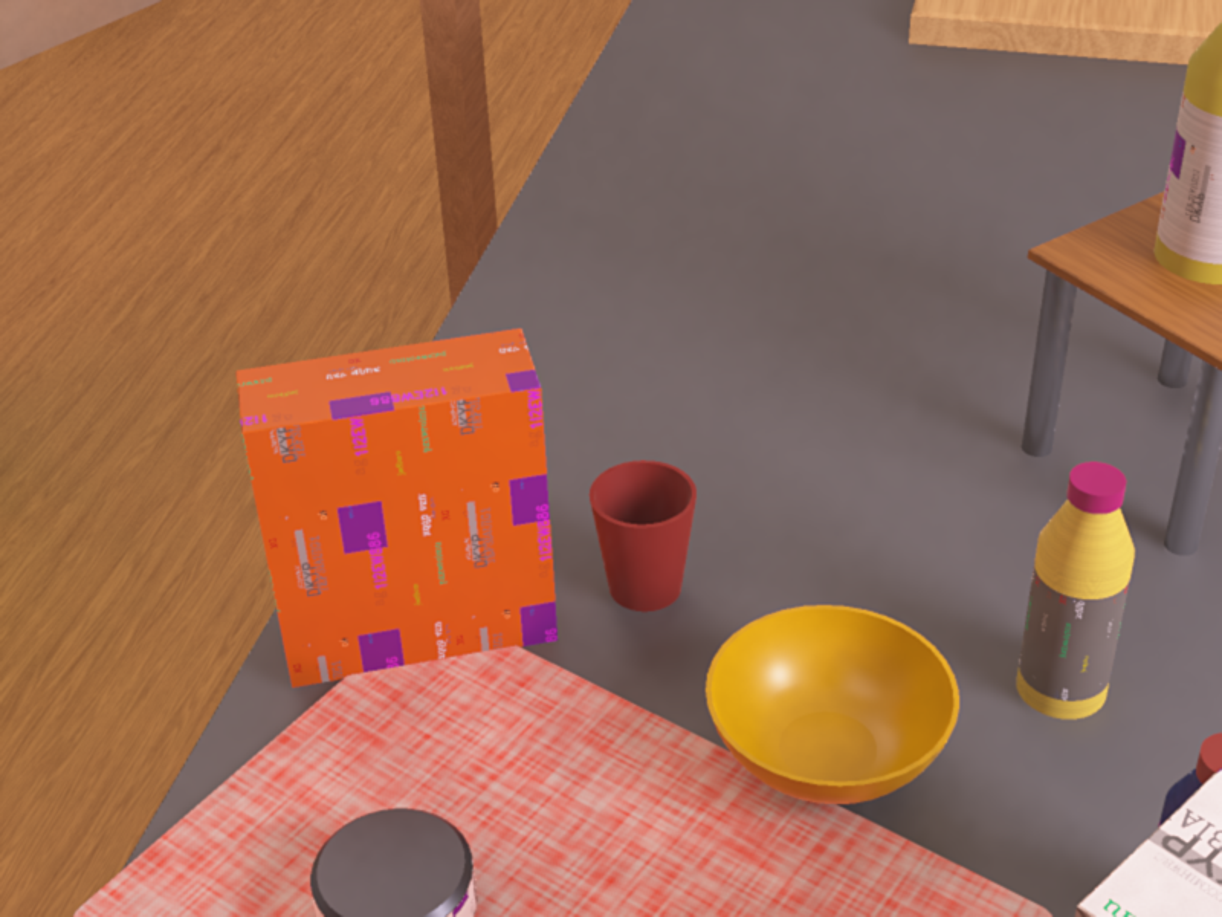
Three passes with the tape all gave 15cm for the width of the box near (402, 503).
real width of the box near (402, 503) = 15cm
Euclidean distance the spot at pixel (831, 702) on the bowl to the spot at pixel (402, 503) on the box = 25.4cm
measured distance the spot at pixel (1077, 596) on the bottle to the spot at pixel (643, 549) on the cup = 23.7cm
